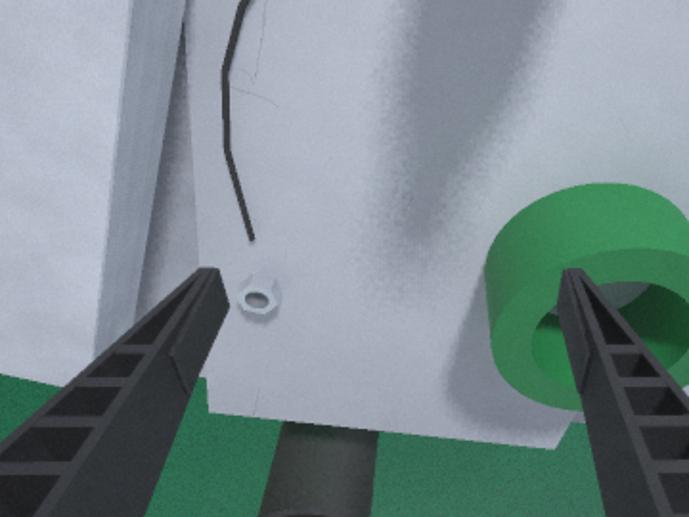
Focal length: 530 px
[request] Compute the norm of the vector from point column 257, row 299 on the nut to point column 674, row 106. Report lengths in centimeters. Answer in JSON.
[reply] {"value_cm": 23.3}
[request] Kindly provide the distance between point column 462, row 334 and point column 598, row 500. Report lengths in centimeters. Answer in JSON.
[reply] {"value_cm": 183.1}
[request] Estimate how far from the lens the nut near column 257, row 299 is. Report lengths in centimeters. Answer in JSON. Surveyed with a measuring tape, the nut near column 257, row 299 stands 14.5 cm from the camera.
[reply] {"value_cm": 14.5}
